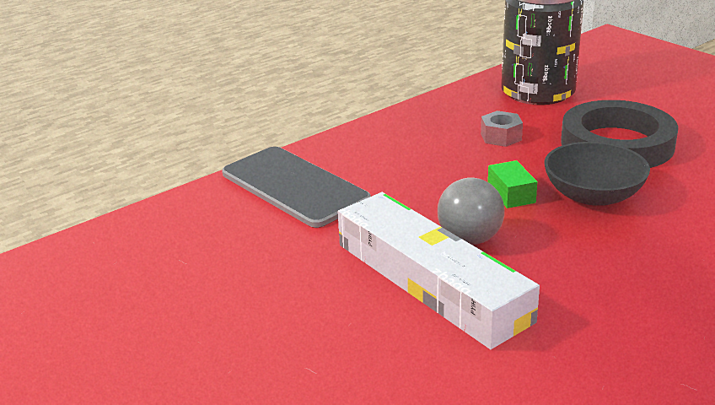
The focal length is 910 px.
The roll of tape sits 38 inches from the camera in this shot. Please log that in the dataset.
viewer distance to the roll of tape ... 38 inches
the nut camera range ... 36.8 inches
